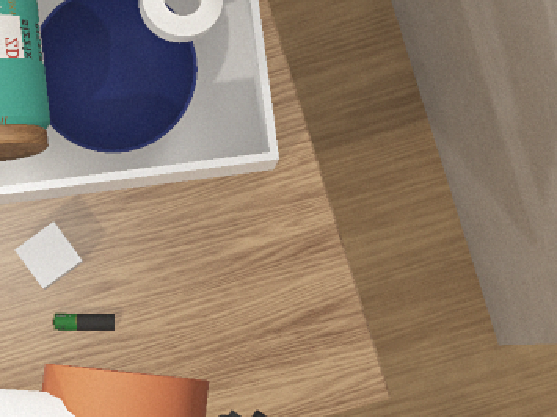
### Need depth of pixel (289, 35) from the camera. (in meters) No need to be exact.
3 metres

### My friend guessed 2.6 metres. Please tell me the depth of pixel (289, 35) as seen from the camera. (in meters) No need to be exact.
3 metres

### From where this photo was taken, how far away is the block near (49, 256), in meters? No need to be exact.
2.1 metres

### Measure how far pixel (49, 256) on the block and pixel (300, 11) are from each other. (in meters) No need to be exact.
0.9 metres

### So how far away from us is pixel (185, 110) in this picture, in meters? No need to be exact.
2.1 metres

